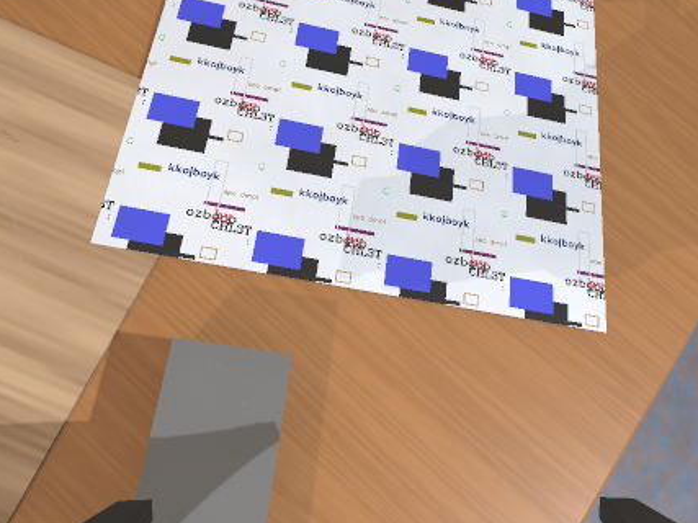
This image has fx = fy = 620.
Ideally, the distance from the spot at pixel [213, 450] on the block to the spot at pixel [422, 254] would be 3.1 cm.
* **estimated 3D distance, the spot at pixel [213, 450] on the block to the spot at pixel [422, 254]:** 11.3 cm
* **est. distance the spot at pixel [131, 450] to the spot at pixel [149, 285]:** 5.9 cm
